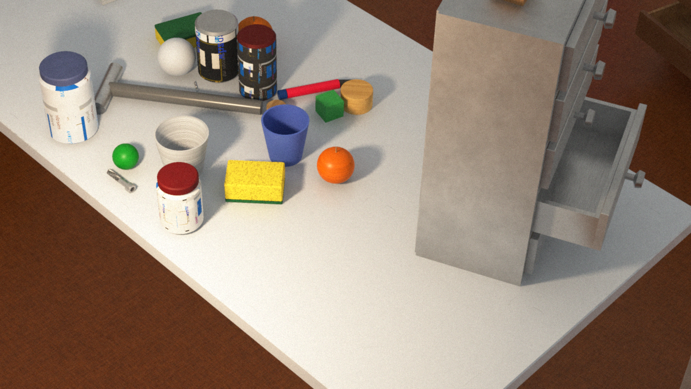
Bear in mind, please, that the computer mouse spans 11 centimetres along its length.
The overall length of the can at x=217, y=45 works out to 13 centimetres.
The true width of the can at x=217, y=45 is 7 centimetres.
